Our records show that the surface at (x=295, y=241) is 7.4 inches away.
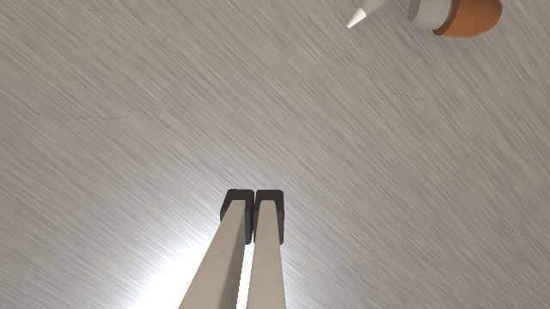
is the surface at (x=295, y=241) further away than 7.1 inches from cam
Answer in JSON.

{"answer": true}

